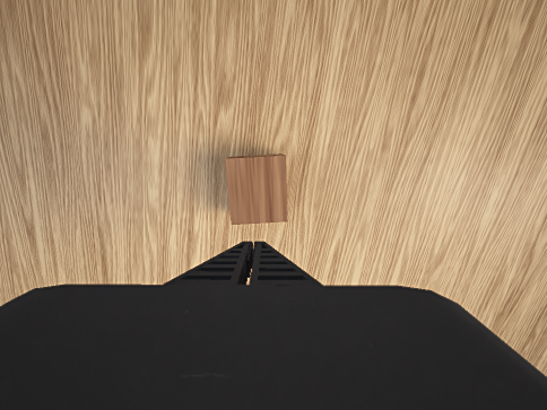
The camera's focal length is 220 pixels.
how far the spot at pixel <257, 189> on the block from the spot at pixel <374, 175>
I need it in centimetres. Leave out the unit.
11.8
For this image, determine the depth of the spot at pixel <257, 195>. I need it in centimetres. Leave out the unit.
18.3
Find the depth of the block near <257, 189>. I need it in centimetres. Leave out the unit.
18.2
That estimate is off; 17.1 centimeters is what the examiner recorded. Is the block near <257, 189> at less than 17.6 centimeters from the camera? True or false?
true
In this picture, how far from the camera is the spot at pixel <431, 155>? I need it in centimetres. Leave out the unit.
20.3
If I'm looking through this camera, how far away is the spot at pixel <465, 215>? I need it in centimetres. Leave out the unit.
22
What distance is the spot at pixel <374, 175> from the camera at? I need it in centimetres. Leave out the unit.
20.5
